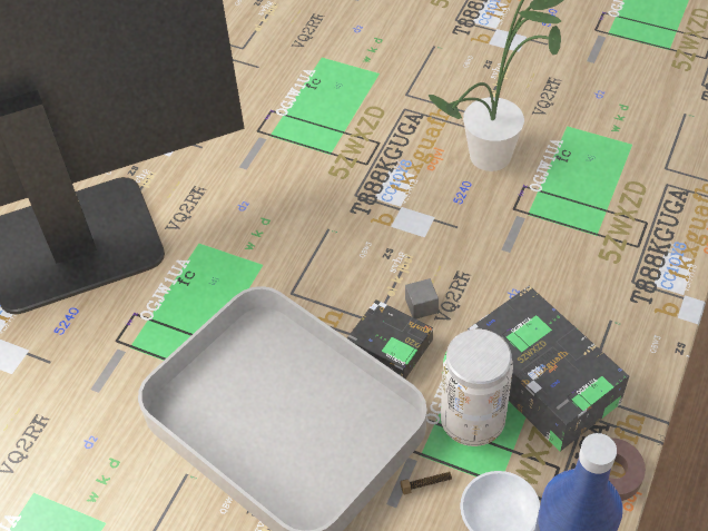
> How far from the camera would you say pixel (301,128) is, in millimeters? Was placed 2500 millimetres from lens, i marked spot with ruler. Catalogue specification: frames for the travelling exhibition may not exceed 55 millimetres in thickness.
2500 millimetres
